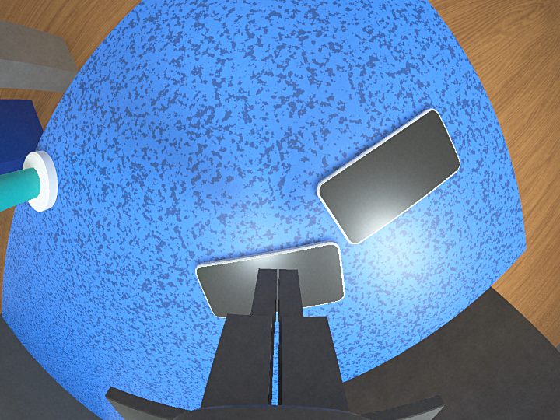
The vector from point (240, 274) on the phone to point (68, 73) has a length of 125.2 centimeters.
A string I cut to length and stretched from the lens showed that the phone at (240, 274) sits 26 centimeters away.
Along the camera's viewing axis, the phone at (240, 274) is 26 centimeters out.
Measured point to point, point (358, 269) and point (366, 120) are 16.7 centimeters apart.
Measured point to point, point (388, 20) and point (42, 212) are 56.9 centimeters apart.
